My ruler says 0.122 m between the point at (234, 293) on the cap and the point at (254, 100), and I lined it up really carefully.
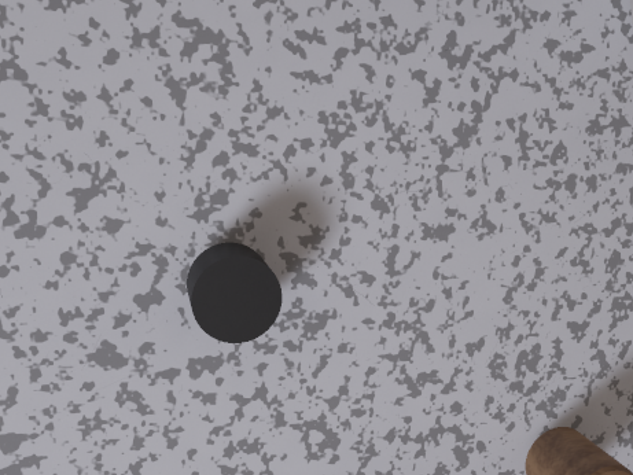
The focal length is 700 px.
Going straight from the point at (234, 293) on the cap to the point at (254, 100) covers 0.122 m.
